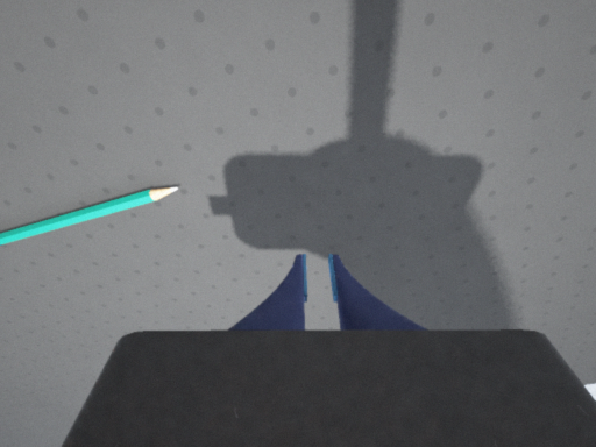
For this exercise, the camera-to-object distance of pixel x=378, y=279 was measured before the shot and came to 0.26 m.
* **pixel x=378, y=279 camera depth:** 0.26 m.
